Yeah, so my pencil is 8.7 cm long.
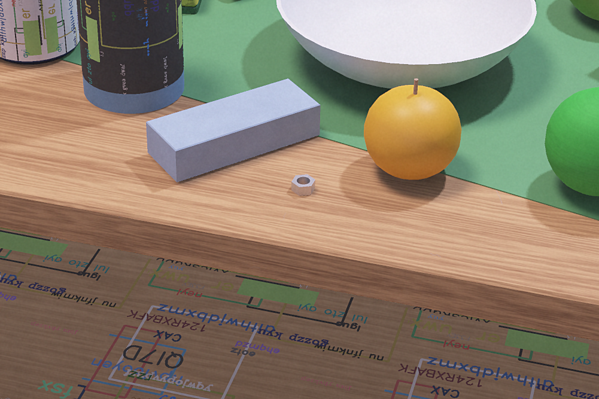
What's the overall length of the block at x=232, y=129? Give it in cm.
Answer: Maybe 11 cm.
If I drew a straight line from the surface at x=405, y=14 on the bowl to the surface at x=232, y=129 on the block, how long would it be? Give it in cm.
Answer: About 22 cm apart.
